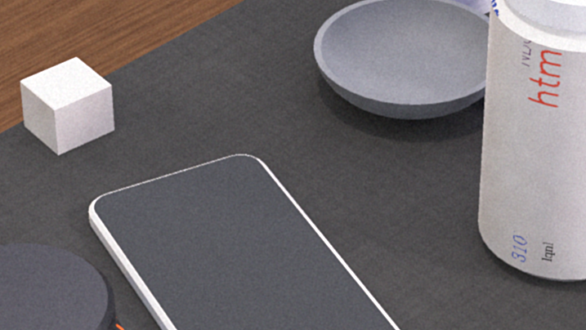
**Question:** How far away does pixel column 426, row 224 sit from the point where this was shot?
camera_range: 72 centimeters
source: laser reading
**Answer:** 72 centimeters

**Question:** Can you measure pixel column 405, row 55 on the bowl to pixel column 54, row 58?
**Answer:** ~119.7 centimeters

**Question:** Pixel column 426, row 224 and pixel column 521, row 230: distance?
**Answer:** ~4.4 centimeters

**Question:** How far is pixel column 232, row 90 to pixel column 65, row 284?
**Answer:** ~23.9 centimeters

